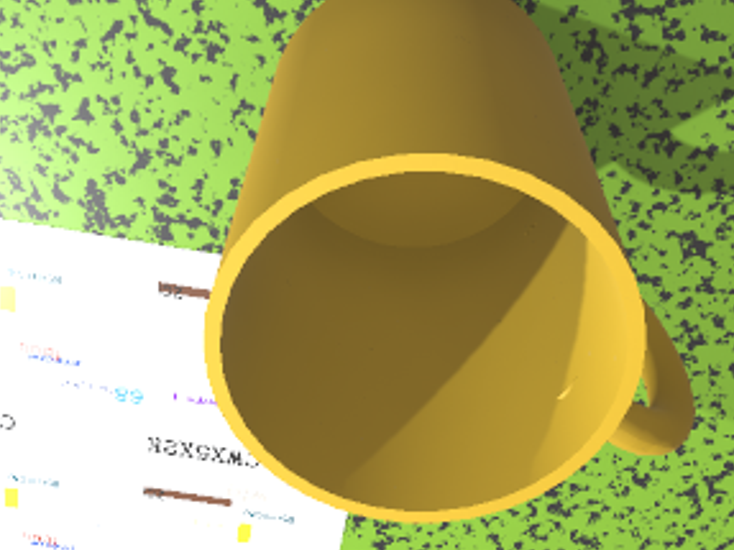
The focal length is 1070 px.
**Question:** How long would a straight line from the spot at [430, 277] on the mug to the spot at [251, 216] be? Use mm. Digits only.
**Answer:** 111

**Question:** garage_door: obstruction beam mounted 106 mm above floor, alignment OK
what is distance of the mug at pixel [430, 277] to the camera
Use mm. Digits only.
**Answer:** 284

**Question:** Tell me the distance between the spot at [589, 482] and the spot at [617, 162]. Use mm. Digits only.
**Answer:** 111

